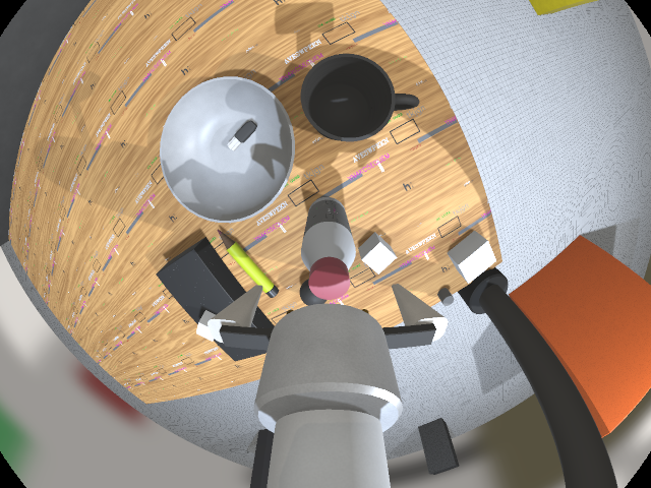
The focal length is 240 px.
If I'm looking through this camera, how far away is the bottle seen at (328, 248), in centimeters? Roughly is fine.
Around 19 cm
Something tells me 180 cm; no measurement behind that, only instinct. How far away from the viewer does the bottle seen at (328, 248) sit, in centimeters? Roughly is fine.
Around 19 cm
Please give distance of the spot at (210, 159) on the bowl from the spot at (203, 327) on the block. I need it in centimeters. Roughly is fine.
Around 24 cm
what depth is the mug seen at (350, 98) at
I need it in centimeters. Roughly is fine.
Around 25 cm
